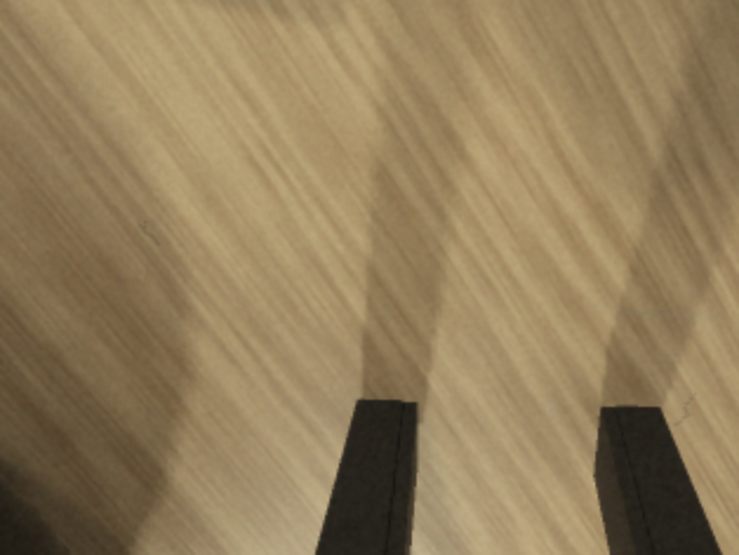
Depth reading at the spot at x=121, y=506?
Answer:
Depth: 17.3cm.
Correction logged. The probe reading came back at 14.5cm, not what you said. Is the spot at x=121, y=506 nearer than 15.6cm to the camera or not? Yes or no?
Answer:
yes
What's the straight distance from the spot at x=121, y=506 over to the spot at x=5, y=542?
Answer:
Straight line: 3.6cm.
